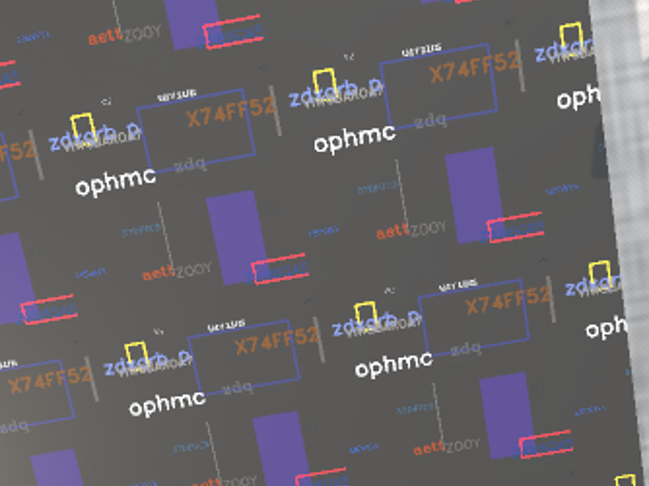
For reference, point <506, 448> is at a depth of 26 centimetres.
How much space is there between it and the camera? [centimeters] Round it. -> 26 centimetres
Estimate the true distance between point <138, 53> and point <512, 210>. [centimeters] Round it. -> 11 centimetres
